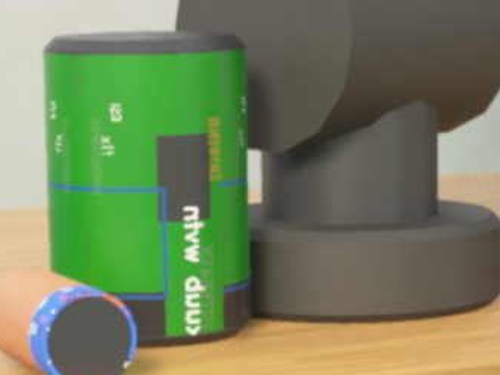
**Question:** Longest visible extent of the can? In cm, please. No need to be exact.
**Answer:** Approx. 11 cm

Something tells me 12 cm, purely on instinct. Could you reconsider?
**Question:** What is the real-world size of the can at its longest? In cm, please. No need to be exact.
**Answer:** Approx. 11 cm

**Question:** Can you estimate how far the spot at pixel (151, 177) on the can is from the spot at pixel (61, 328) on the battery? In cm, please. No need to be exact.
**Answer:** Approx. 9 cm

